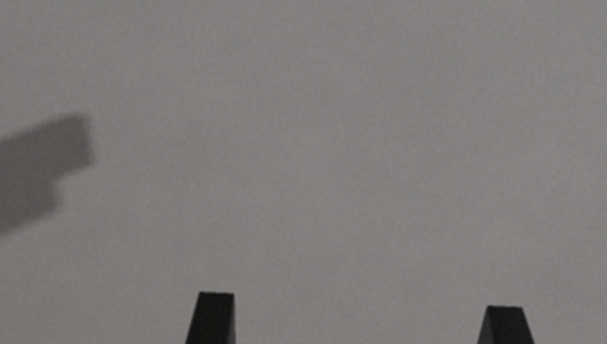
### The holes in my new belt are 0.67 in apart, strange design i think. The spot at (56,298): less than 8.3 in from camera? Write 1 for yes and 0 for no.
0

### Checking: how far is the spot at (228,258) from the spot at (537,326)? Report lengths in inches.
4.4 in

